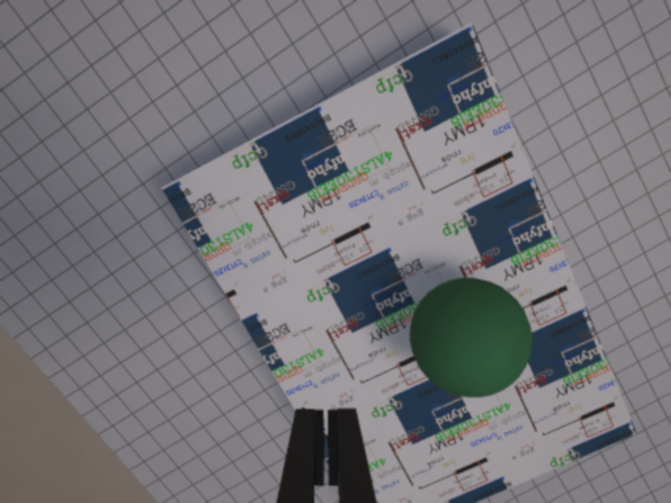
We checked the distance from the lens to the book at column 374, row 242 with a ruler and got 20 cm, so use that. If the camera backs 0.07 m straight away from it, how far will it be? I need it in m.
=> 0.27 m.
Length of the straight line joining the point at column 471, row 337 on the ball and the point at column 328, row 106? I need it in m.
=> 0.099 m.
